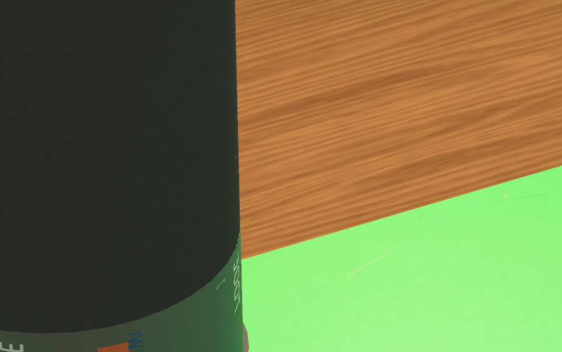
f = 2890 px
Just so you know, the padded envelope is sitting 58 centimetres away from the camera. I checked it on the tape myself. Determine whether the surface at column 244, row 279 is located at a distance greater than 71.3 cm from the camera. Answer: yes
